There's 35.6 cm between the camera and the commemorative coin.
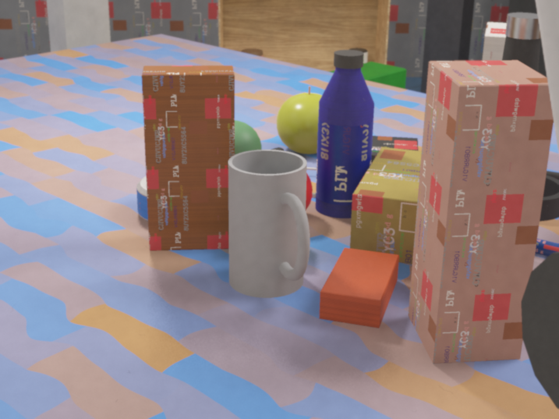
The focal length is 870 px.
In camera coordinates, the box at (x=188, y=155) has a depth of 79.7 cm.
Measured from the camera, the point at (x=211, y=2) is 427.5 cm away.
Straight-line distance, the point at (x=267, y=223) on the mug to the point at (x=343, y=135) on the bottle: 19.5 cm.
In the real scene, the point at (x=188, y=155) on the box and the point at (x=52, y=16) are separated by 212.7 cm, point to point.
